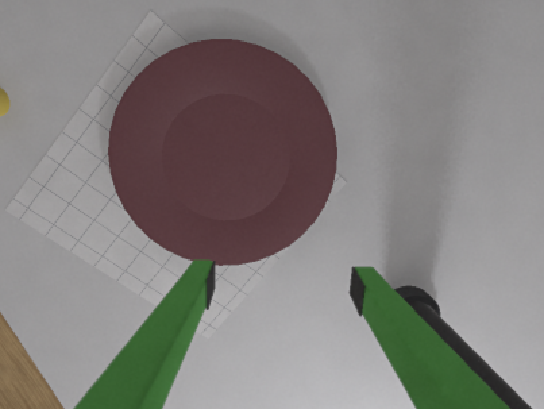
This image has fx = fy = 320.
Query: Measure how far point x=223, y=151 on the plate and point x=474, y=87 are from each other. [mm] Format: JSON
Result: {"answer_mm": 327}
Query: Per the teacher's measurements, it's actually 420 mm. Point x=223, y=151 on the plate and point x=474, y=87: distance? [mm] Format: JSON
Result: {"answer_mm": 420}
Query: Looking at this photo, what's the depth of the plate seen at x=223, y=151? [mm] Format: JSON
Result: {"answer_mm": 487}
